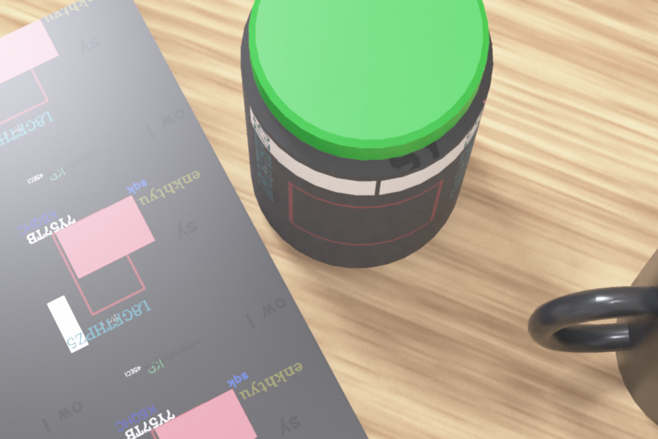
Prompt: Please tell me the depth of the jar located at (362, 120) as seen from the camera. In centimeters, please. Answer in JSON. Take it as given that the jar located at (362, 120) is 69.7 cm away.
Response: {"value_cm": 69.7}

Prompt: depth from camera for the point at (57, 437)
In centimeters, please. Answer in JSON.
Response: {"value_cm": 82.8}

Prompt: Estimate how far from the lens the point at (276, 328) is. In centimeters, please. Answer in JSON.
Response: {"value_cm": 84.4}

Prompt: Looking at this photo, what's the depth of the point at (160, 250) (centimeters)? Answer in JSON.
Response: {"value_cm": 85.3}

